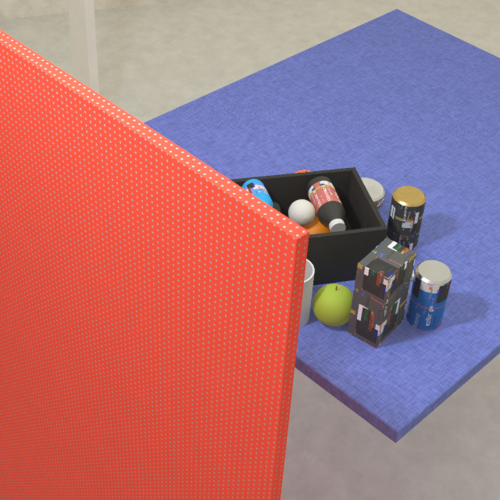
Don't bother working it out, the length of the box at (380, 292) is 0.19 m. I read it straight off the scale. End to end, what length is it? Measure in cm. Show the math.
Real span = 19.0 cm, as given
Answer: 19.0 cm
